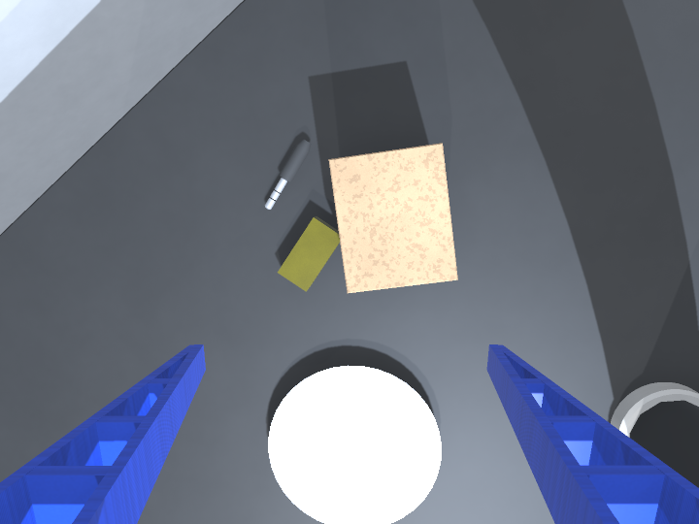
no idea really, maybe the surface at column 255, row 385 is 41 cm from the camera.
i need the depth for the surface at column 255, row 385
49 cm

